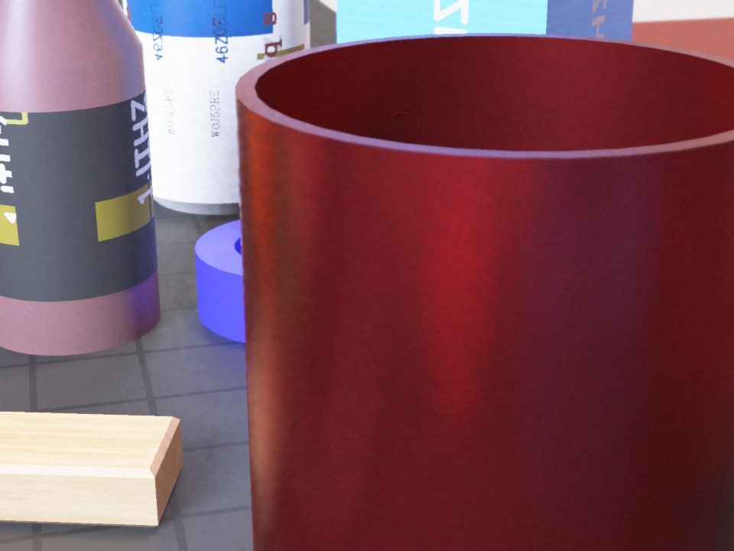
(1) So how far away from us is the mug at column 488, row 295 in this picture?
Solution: 16.6cm
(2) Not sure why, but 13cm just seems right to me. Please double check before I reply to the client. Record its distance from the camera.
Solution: 16.6cm
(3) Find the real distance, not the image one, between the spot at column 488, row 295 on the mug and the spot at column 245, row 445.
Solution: 12.6cm
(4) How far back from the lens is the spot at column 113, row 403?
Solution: 29.9cm
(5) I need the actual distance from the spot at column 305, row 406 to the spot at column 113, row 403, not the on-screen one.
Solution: 12.3cm
